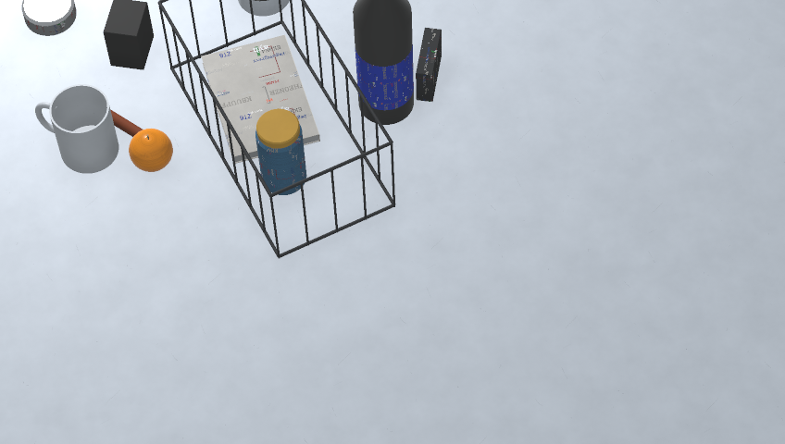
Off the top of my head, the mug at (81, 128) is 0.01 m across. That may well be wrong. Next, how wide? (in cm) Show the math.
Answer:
Distance from the camera ≈ 320.0 cm
Opposite edges: (57, 144), (110, 113)
Apparent size = sqrt((110 - 57)^2 + (144 - 113)^2) = 61 px
Focal length ≈ 2100 px
Physical size = distance from the camera * apparent size / focal length = 320.0 * 61 / 2100 = 9.3 cm
